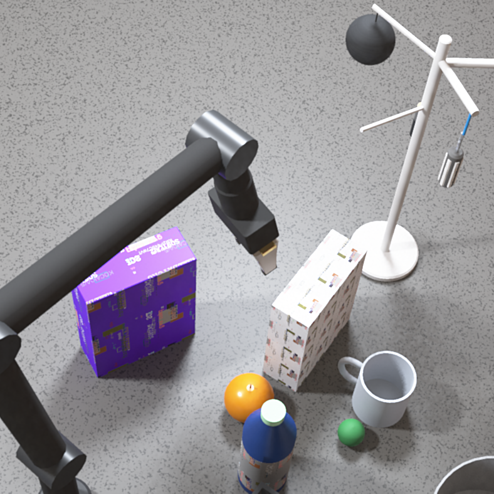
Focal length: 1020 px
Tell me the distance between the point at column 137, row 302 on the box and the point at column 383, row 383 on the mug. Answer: 40 centimeters or so.
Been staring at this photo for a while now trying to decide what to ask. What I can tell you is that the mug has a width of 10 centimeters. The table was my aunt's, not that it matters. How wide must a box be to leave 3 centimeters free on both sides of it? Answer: That would be 16 centimeters.
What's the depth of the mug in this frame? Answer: The depth is 158 centimeters.
